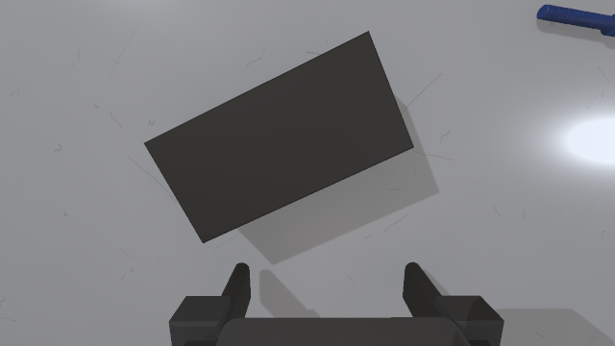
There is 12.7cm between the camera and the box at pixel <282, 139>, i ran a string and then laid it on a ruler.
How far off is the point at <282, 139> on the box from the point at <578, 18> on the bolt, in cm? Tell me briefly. I get 18.2cm.
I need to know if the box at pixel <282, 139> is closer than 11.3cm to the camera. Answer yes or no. No
